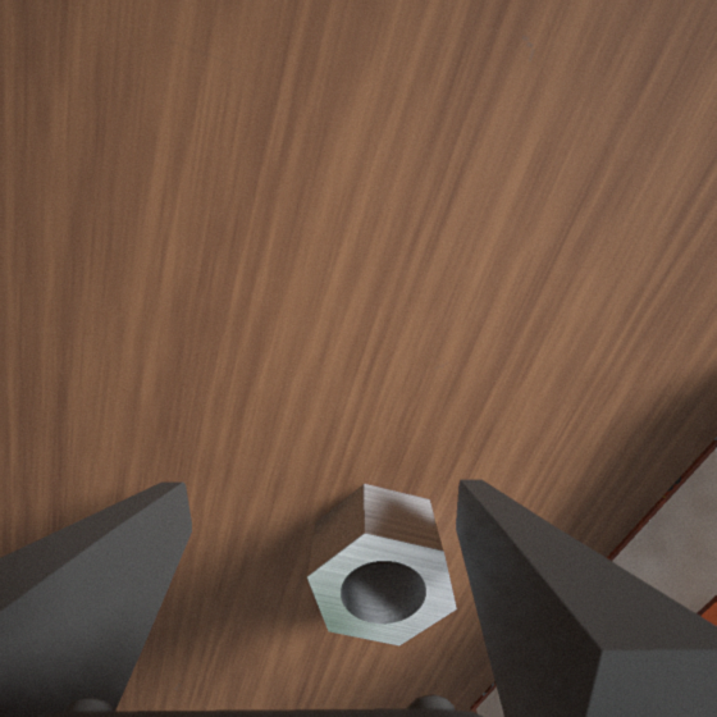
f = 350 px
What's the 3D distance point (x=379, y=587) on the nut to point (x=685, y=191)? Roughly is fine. About 14 cm.
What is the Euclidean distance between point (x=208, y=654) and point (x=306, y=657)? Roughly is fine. Around 4 cm, point to point.
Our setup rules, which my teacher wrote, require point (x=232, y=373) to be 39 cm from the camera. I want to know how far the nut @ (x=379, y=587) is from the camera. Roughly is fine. The nut @ (x=379, y=587) sits about 11 cm away.
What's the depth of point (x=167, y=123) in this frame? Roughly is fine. About 8 cm.
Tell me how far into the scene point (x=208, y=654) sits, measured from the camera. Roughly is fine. Somewhere near 14 cm.
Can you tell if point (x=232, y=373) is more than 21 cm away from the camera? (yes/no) No.
